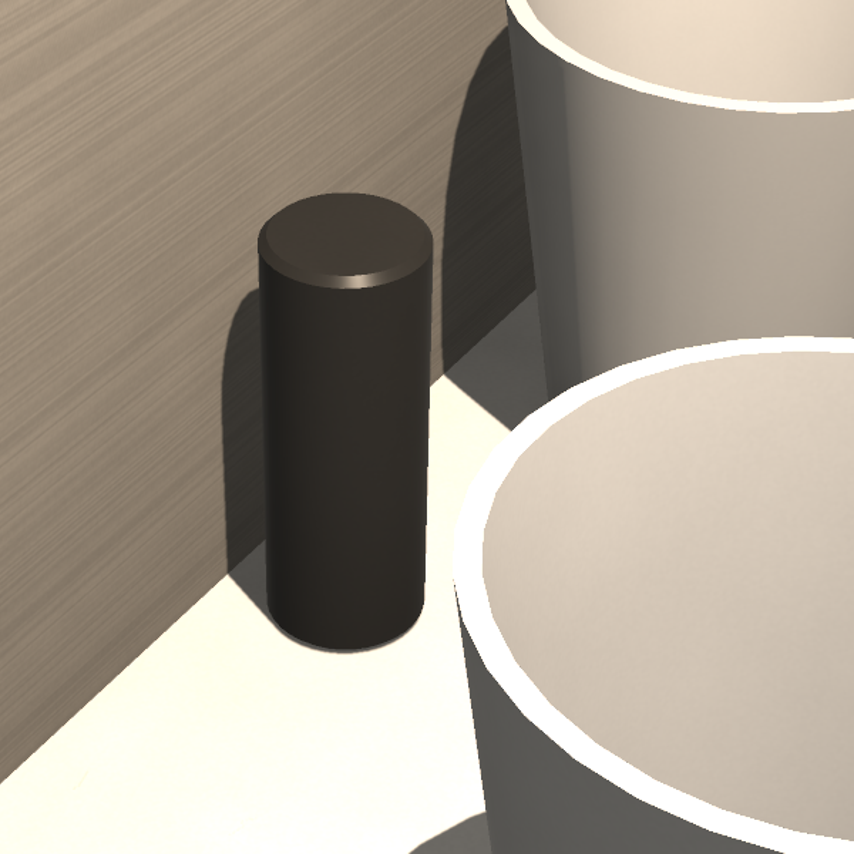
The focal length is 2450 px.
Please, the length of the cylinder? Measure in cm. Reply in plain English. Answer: It measures roughly 7.3 centimeters.
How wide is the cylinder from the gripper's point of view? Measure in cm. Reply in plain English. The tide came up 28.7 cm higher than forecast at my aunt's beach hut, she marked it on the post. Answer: My estimate is 2.5 centimeters.
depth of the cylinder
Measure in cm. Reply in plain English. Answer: Its depth is about 35.7 centimeters.
